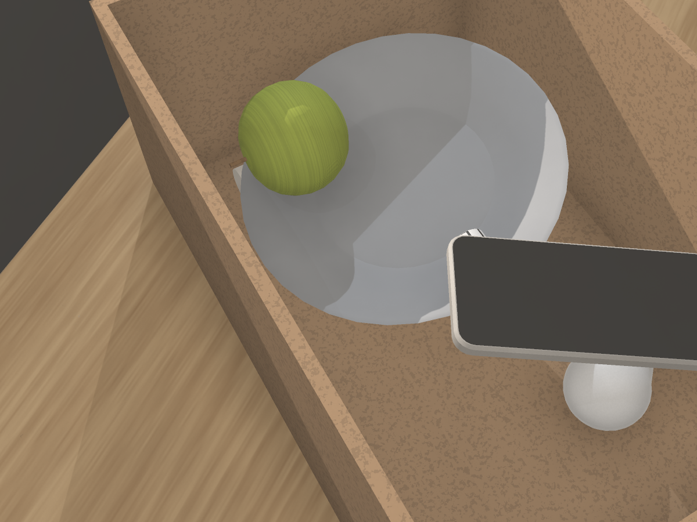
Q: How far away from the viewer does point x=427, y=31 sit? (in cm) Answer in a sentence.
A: Measured from the camera, point x=427, y=31 is 61.9 cm away.
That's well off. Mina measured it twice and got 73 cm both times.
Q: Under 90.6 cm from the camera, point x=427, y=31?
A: Yes
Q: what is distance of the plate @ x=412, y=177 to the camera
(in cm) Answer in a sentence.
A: Measured from the camera, the plate @ x=412, y=177 is 61.1 cm away.
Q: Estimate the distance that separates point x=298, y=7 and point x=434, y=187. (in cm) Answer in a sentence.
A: The segment joining point x=298, y=7 and point x=434, y=187 has a length of 16.9 cm.
